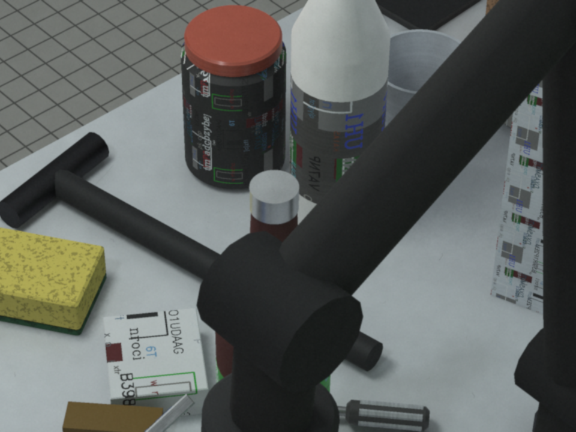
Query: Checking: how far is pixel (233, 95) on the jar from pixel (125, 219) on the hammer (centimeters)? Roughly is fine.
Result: 13 cm
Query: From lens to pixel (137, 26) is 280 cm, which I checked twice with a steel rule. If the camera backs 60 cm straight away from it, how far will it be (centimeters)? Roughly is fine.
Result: 340 cm
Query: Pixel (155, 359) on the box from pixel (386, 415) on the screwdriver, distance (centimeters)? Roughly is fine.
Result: 18 cm
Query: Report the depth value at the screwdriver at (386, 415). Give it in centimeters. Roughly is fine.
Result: 131 cm
